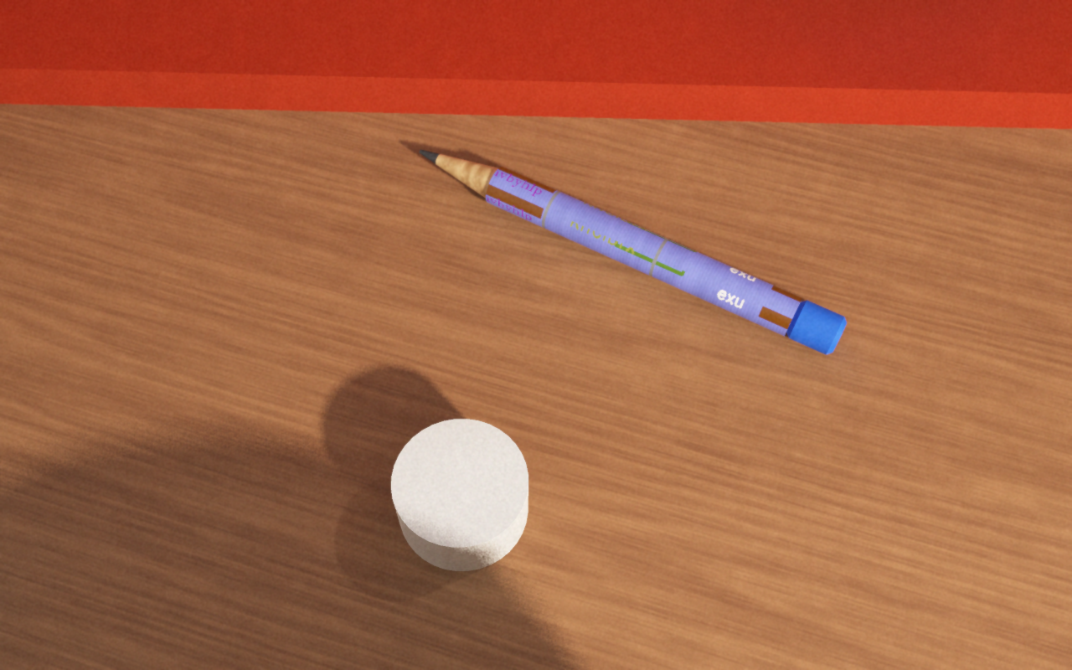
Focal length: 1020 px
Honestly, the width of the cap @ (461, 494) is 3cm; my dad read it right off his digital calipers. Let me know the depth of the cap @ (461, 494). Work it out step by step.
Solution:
Physical size ≈ 3.0 cm (your figure)
Endpoints: (392, 494), (528, 494)
Size in the image = 528 - 392 = 136 px
Depth = focal length * physical size / size in the image = 1020 * 3.0 / 136 = 22.5 cm
